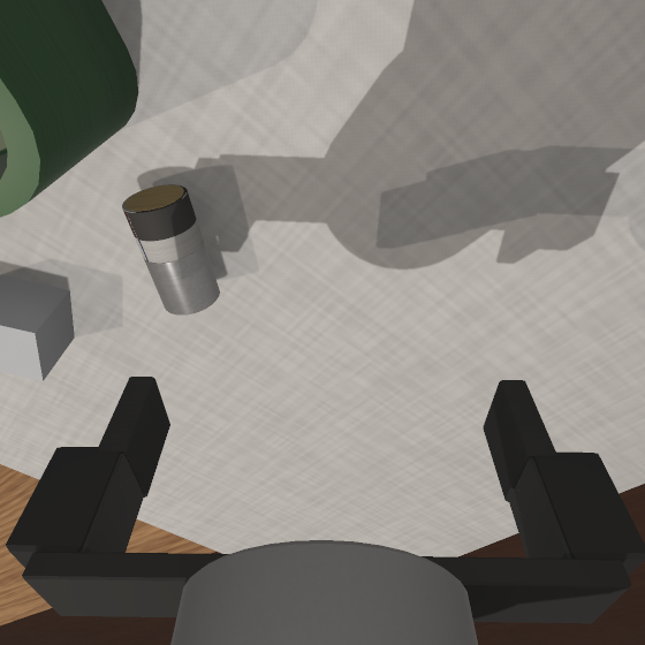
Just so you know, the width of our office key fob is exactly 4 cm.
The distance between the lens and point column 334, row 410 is 28 cm.
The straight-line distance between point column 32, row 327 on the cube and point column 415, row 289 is 18 cm.
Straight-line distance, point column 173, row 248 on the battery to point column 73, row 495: 10 cm.
